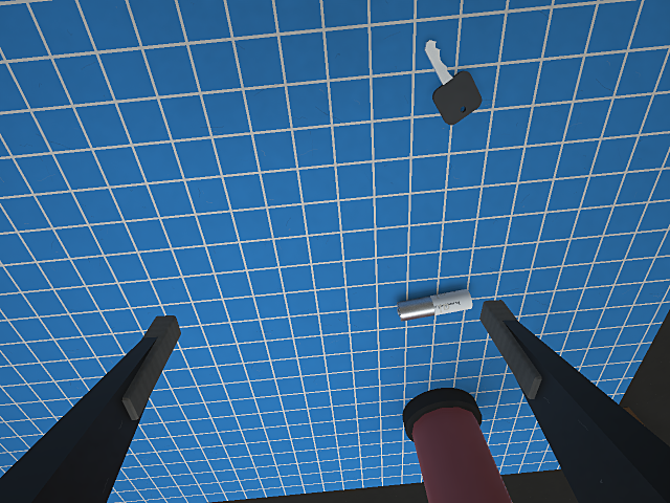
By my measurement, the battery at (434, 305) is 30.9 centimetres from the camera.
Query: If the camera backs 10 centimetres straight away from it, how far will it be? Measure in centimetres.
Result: 40.9 centimetres.
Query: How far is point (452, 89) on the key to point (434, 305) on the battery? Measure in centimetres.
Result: 17.6 centimetres.
